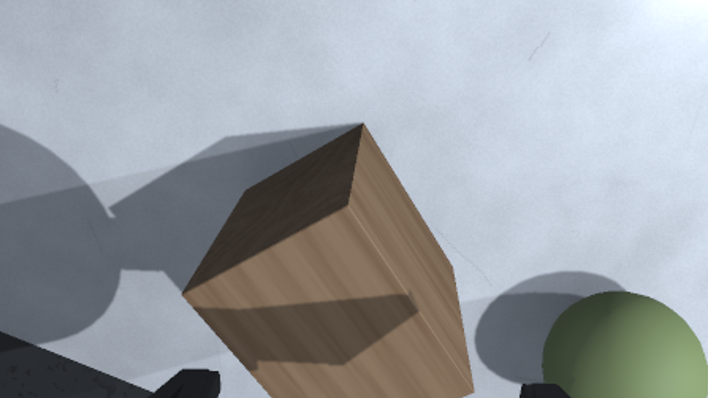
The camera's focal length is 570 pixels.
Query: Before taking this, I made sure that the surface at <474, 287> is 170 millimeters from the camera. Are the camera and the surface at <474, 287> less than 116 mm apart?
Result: Nope
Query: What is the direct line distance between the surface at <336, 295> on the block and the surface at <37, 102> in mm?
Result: 102
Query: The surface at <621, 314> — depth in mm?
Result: 141
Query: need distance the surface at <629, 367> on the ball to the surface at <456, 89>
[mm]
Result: 82
